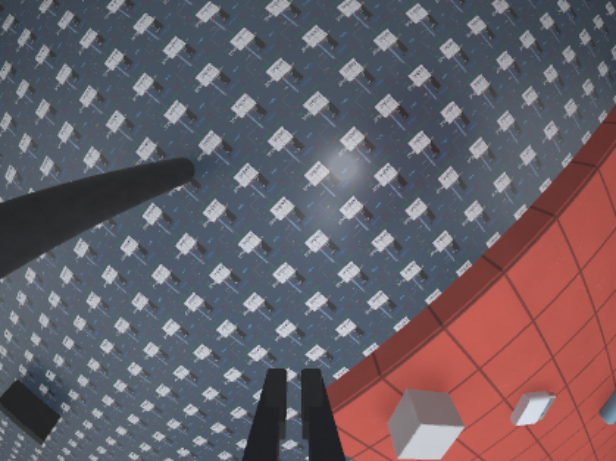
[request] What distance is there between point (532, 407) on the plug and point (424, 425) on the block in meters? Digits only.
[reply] 0.115
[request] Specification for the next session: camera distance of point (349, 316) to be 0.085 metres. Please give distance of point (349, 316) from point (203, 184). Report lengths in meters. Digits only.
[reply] 0.685
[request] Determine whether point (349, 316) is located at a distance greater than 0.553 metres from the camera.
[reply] Yes.
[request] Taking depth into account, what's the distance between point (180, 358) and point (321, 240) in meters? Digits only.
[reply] 0.743
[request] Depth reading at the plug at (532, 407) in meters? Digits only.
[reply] 0.198
